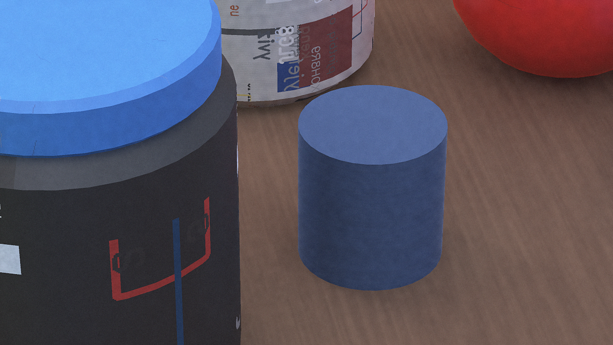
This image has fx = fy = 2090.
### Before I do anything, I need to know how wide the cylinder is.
0.04 metres

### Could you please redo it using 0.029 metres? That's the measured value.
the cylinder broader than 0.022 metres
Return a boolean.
true

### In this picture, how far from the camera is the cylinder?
0.403 metres

